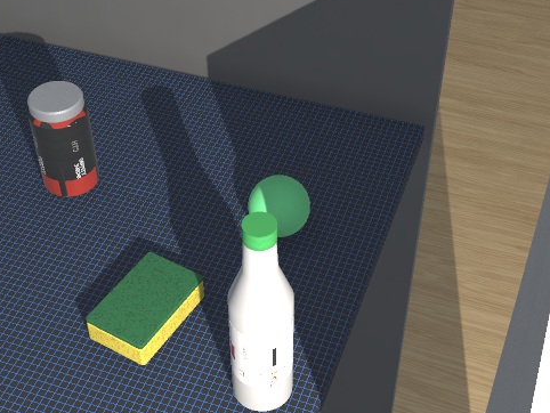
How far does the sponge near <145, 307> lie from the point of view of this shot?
987 mm.

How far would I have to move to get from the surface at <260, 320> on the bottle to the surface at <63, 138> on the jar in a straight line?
379 mm.

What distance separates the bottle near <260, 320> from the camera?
838 mm.

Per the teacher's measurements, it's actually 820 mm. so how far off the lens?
820 mm.

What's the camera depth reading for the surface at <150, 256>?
1017 mm.

